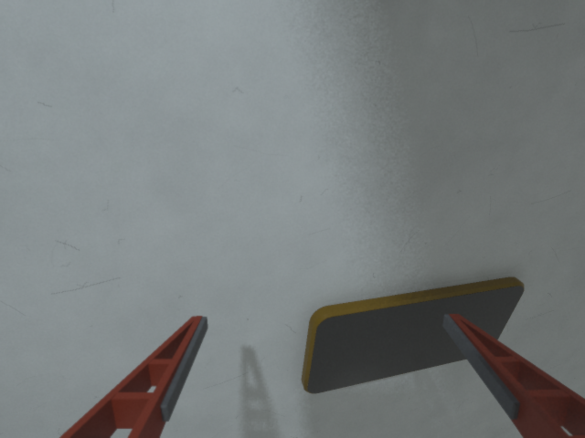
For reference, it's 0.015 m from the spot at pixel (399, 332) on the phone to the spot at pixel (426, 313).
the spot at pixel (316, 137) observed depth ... 0.107 m
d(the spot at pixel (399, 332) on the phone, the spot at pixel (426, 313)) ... 0.015 m
